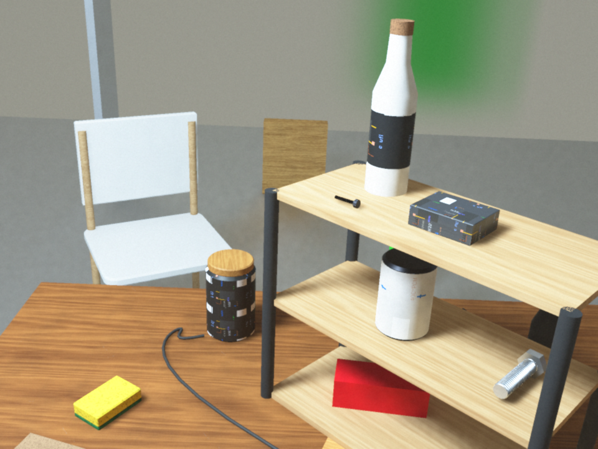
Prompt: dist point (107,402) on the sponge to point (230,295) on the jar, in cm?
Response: about 27 cm

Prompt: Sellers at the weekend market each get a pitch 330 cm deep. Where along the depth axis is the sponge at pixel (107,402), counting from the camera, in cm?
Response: about 99 cm

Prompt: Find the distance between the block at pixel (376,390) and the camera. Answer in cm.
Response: about 99 cm

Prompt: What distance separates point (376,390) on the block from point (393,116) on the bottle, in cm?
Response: about 42 cm

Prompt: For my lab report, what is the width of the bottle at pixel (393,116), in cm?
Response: about 6 cm

